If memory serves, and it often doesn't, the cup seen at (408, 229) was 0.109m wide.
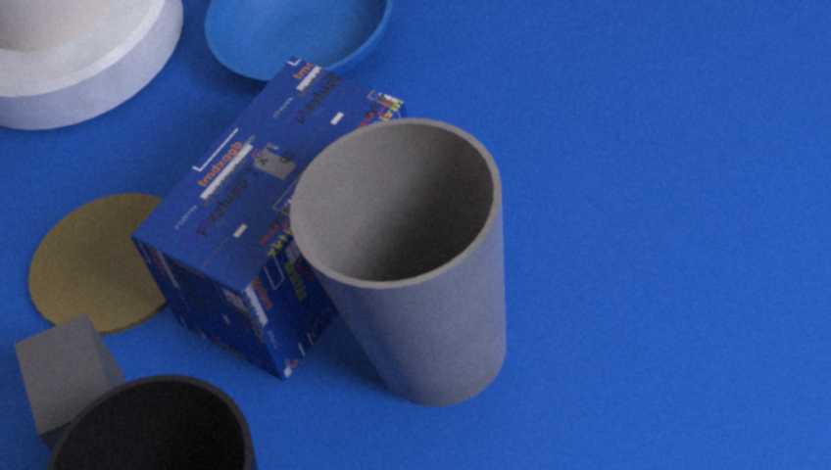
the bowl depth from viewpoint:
0.806m.
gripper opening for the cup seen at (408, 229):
0.079m.
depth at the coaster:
0.731m.
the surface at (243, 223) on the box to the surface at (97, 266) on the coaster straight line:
0.125m.
